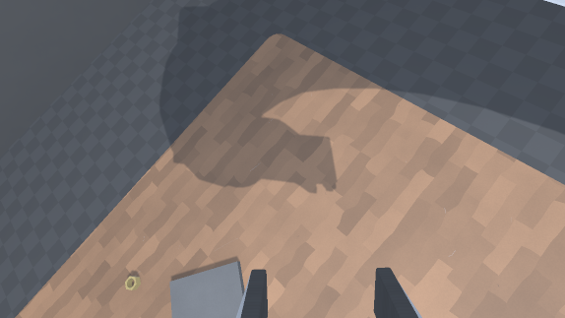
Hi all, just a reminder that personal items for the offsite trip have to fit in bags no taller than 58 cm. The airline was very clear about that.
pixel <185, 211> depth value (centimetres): 25
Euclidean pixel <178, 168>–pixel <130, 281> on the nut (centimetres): 10
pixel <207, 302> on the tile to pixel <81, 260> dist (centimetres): 13
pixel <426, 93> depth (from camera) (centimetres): 22
